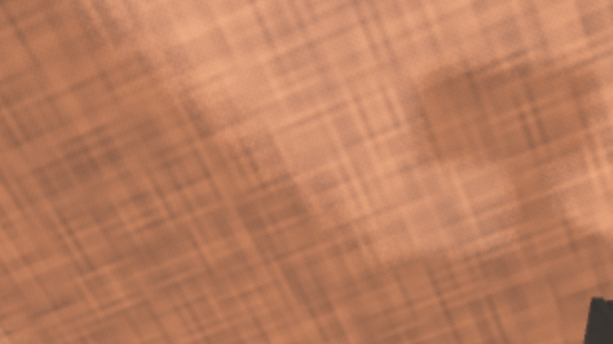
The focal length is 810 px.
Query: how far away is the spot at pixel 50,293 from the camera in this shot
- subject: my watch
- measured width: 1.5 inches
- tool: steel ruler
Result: 12.4 inches.
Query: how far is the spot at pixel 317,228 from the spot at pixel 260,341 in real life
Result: 2.2 inches.
